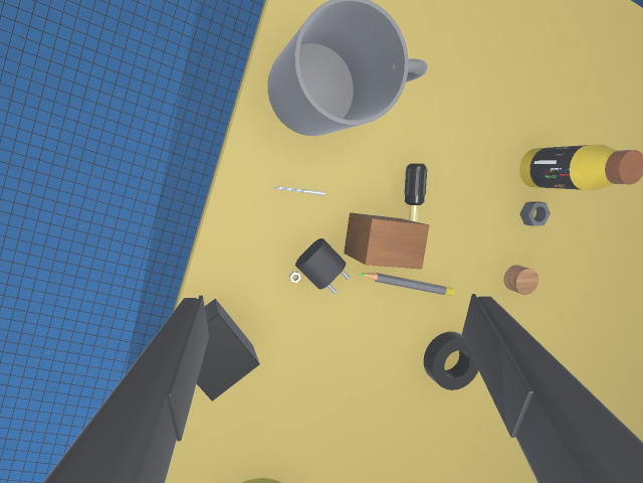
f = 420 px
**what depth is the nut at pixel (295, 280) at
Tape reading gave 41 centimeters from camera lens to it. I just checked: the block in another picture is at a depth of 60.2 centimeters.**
From what you told me, 41 centimeters.

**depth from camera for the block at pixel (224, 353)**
The camera is 35.7 centimeters from the block at pixel (224, 353).

